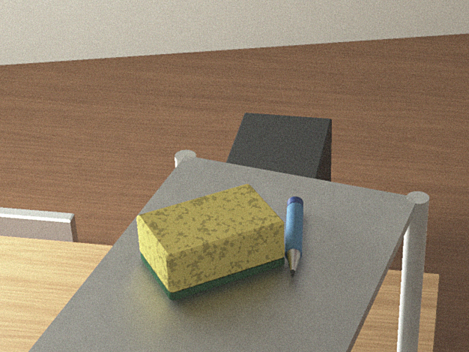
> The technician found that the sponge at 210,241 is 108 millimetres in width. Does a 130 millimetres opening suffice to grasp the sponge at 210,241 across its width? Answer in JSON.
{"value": true}
